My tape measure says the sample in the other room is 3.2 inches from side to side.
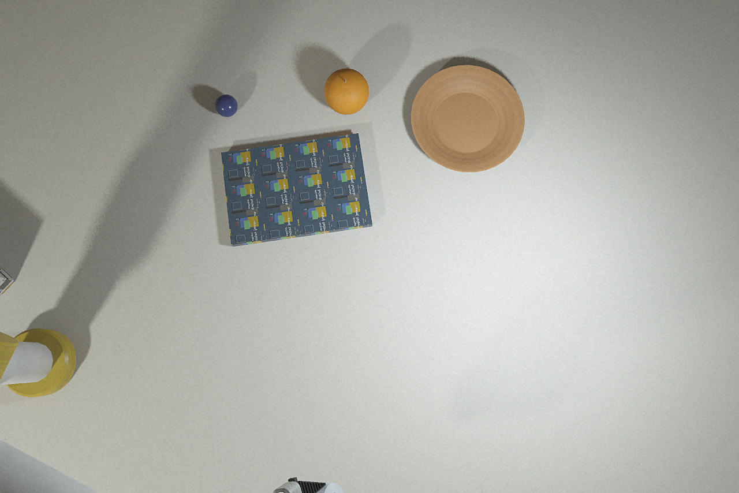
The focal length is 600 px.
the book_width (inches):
6.6
